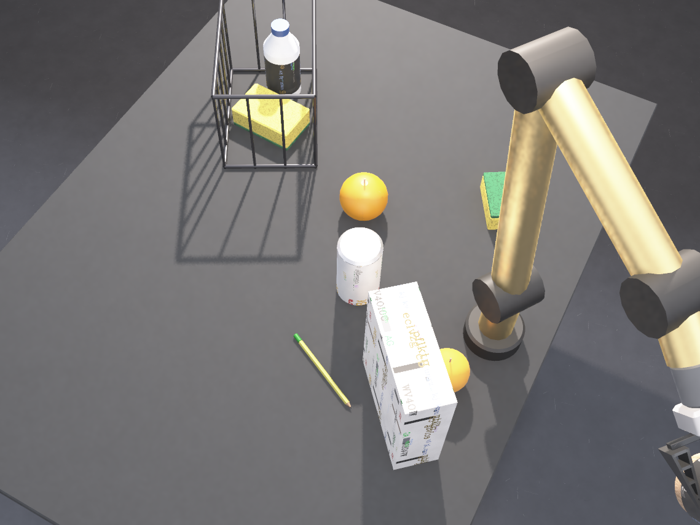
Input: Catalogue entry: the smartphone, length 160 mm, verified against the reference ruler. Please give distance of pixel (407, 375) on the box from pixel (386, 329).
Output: 67 mm
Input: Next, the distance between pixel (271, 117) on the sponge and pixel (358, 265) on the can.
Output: 381 mm
